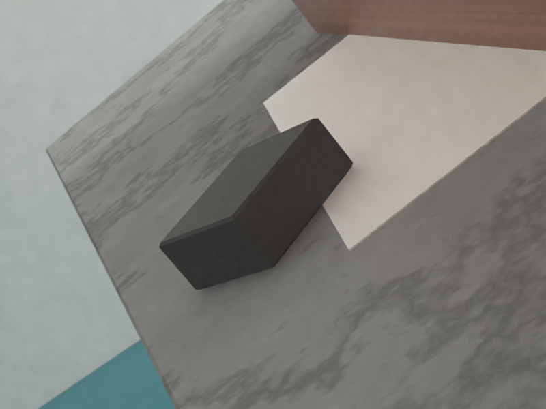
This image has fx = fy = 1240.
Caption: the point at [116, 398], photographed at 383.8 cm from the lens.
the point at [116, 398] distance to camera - 383.8 cm
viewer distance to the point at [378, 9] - 64 cm
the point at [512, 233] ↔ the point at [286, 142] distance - 16.1 cm
